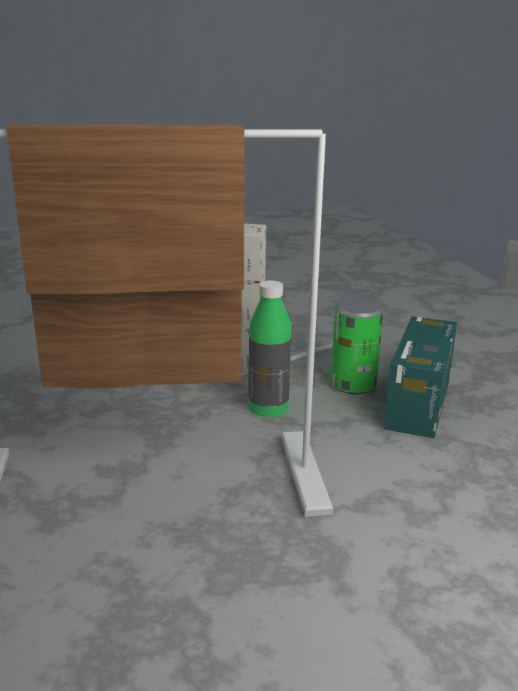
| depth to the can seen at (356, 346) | 39 inches |
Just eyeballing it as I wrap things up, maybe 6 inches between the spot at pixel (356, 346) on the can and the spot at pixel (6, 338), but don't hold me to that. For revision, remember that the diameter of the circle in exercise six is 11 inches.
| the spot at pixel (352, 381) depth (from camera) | 40 inches |
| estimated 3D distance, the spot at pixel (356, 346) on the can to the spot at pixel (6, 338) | 23 inches |
